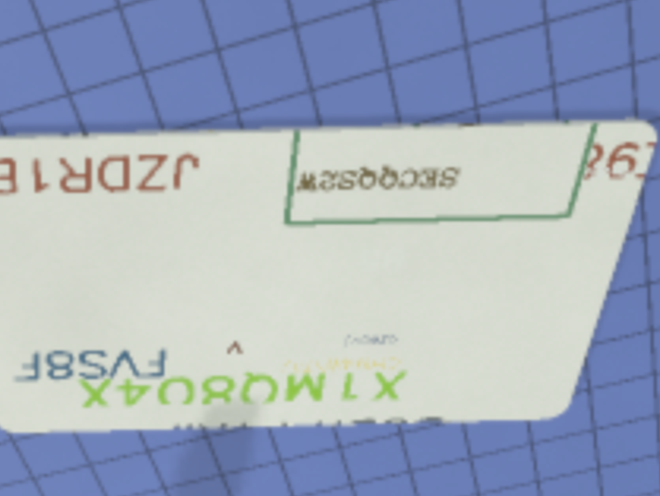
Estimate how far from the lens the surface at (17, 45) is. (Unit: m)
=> approximately 0.157 metres
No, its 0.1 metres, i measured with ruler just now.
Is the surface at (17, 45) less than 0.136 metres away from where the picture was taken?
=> yes
